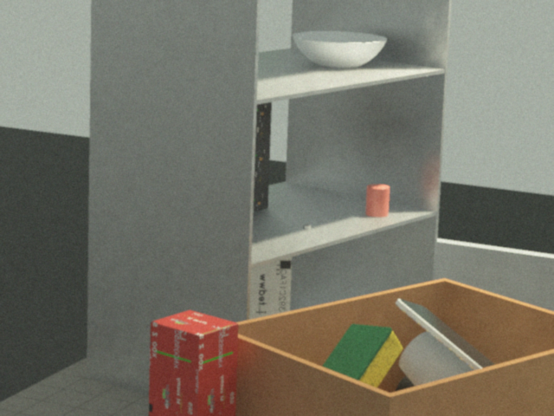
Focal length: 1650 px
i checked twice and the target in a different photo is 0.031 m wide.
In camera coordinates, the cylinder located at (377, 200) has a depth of 2.4 m.
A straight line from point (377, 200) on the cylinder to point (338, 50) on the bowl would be 0.2 m long.
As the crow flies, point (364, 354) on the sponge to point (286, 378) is 0.1 m.
